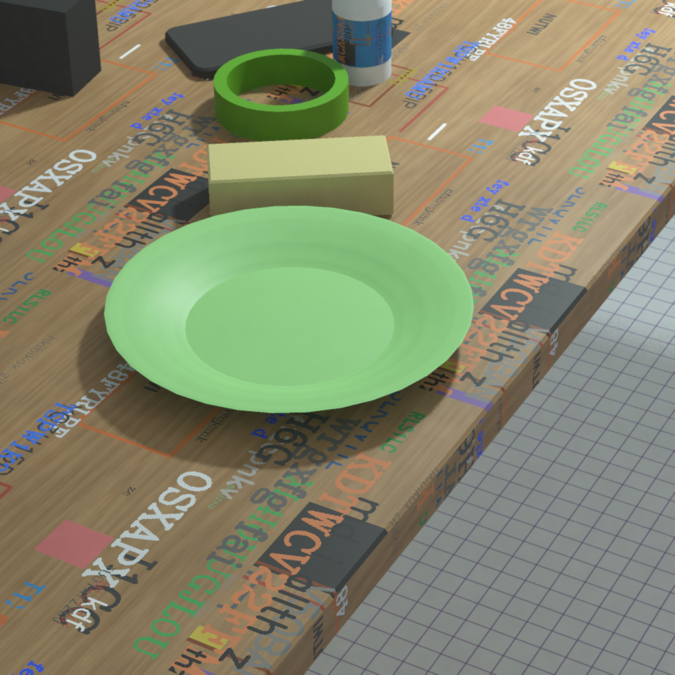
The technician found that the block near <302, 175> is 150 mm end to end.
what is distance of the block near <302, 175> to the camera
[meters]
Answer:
The camera is 1.591 m from the block near <302, 175>.
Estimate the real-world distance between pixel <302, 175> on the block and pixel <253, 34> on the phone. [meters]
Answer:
0.326 m
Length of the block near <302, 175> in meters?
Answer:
It's 0.15 m long.
